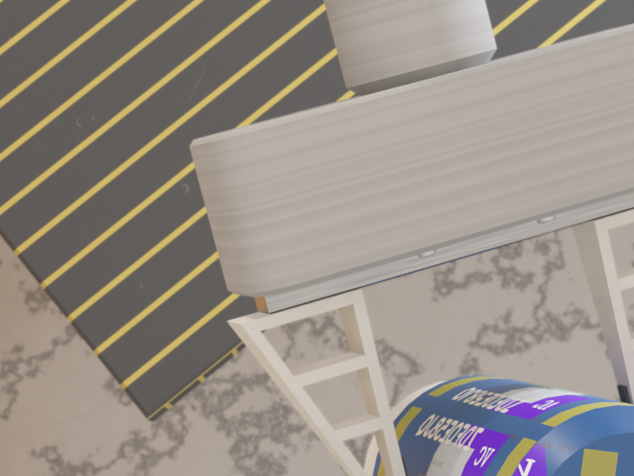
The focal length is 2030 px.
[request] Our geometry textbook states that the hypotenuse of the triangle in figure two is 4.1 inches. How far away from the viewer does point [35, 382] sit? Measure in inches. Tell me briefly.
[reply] Point [35, 382] sits 64.4 inches from the camera.
